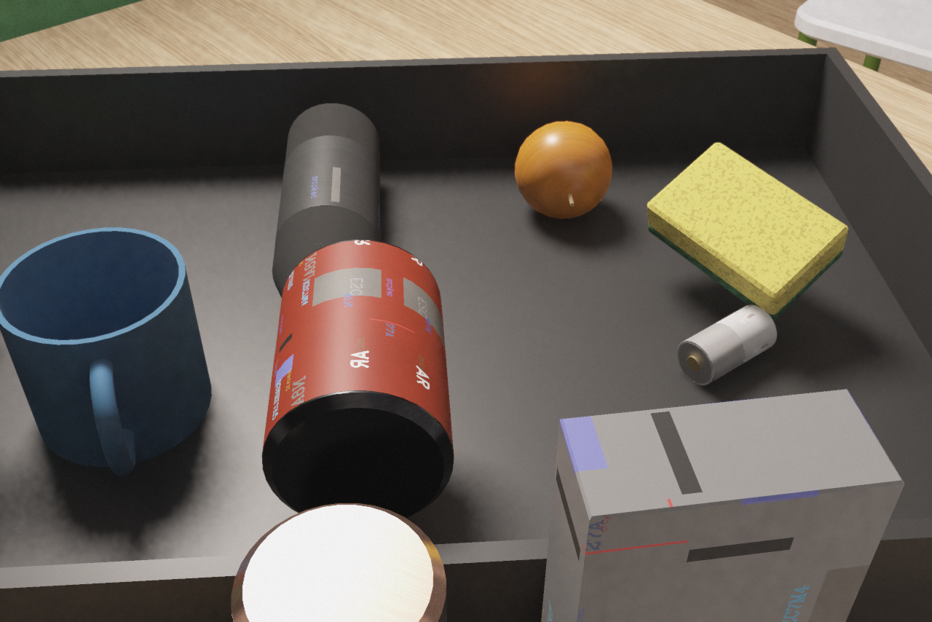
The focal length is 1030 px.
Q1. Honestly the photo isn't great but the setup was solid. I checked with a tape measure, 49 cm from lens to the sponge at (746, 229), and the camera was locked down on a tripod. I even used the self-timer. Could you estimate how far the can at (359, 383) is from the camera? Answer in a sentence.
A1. In camera coordinates, the can at (359, 383) has a depth of 33.2 cm.

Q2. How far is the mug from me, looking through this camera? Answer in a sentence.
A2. The mug has a depth from the camera of 40.8 cm.

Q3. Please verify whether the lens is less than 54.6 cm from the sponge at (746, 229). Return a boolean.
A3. true

